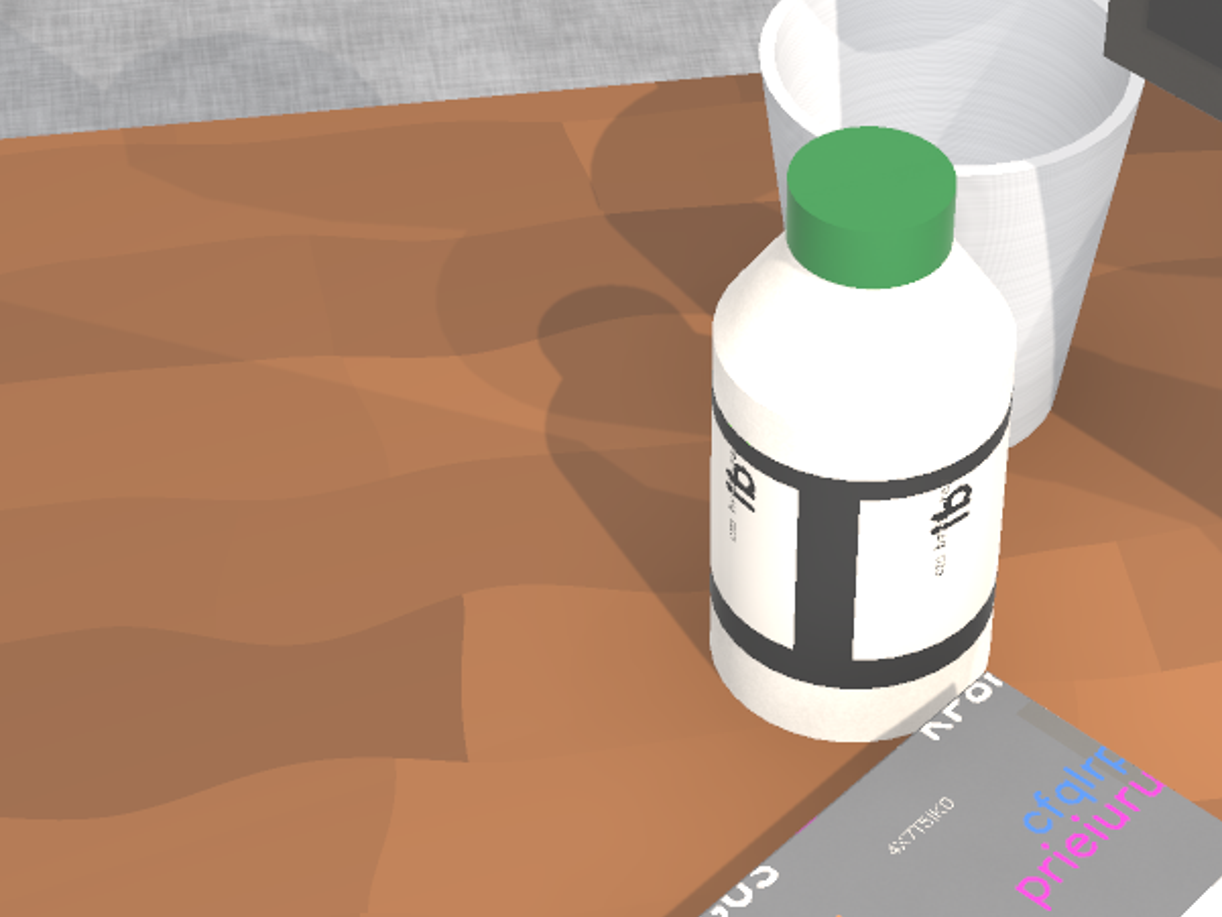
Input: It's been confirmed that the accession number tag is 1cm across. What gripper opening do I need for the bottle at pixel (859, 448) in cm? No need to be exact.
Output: 5
